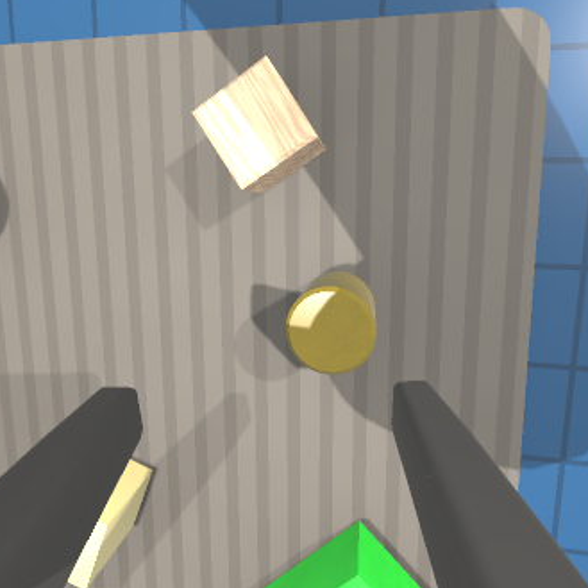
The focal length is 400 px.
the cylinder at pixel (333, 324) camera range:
13.4cm
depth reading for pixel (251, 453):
19.3cm
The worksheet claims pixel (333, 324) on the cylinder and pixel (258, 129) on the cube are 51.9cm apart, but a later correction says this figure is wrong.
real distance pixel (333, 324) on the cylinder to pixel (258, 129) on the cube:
7cm
